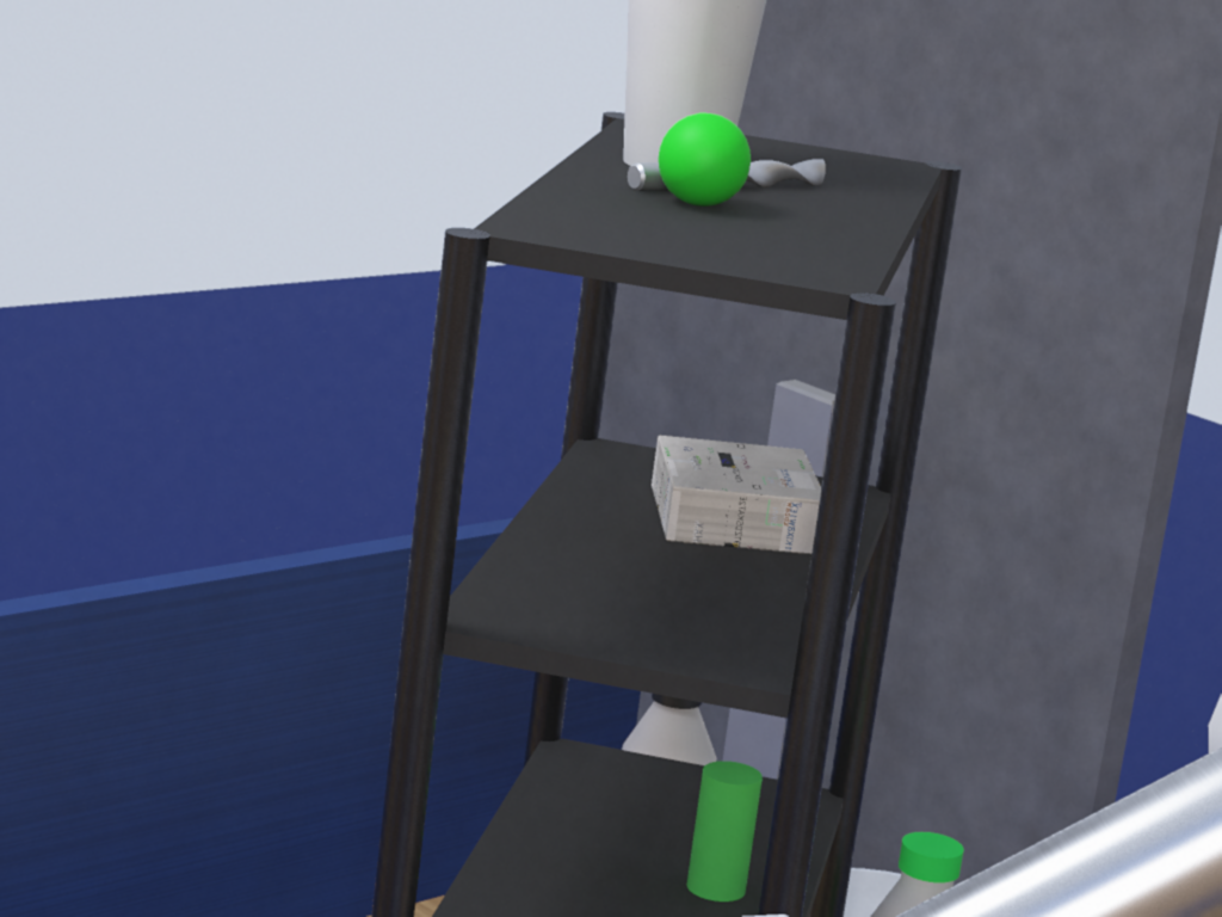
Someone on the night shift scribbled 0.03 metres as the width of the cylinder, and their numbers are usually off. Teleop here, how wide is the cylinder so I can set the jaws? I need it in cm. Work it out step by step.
Distance from the camera ≈ 136.4 cm
Opposite edges: (694, 826), (753, 835)
Size in pixels = √((753 - 694)² + (835 - 826)²) = 60 px
Focal length ≈ 2910 px
Actual size = distance from the camera · size in pixels / focal length = 136.4 · 60 / 2910 = 2.8 cm
